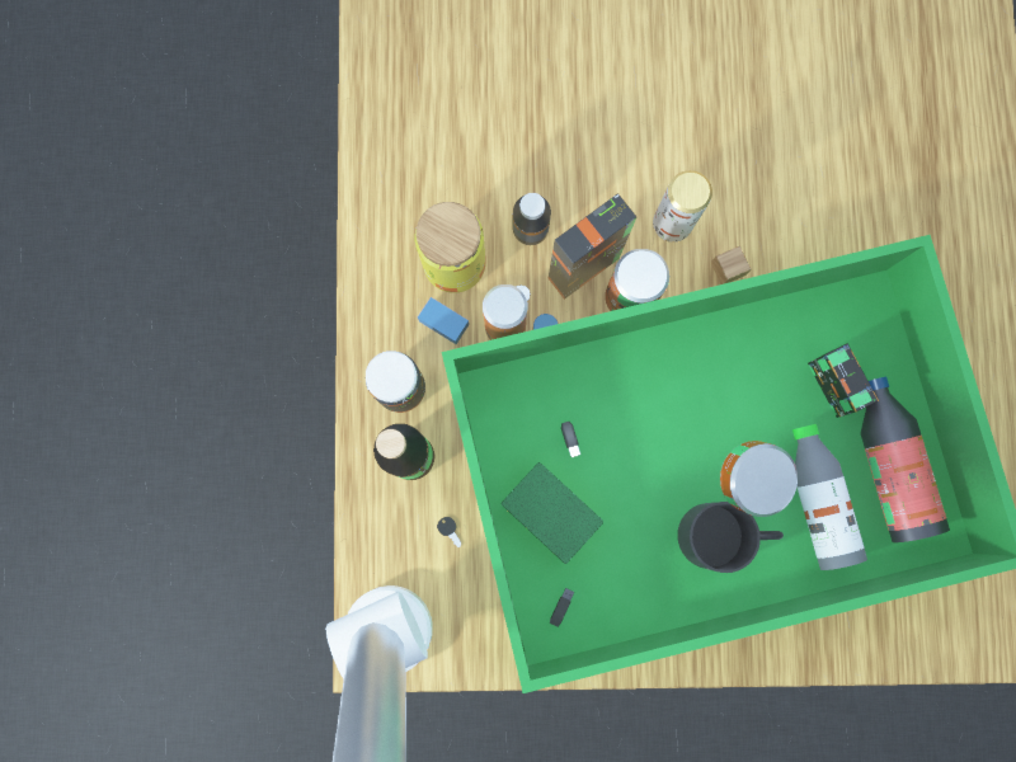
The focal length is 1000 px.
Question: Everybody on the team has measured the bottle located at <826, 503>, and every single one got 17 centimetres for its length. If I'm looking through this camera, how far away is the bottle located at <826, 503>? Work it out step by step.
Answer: Real size ≈ 17.0 cm (given)
Edge pixels: (804, 427), (844, 566)
Size in the image = √((844 - 804)² + (566 - 427)²) = 145 px
Depth = focal length · real size / size in the image = 1000 · 17.0 / 145 = 117.2 cm
